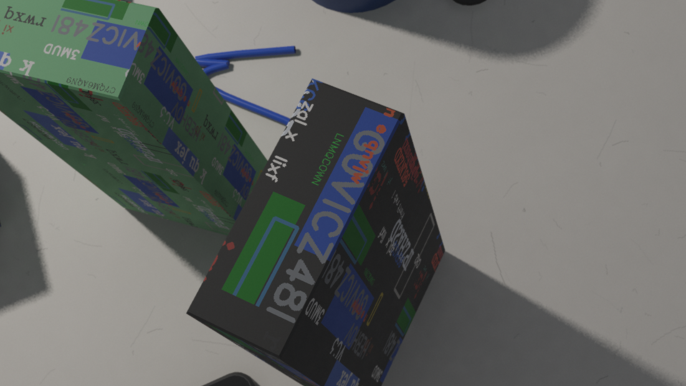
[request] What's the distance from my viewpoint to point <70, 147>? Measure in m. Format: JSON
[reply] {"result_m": 0.417}
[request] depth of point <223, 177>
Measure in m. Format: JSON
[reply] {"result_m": 0.427}
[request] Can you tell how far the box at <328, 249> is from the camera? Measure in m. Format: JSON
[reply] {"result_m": 0.301}
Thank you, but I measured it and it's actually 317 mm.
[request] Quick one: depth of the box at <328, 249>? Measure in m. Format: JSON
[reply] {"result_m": 0.317}
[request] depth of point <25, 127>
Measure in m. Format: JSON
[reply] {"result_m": 0.429}
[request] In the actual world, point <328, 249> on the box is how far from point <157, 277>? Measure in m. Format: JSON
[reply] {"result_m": 0.228}
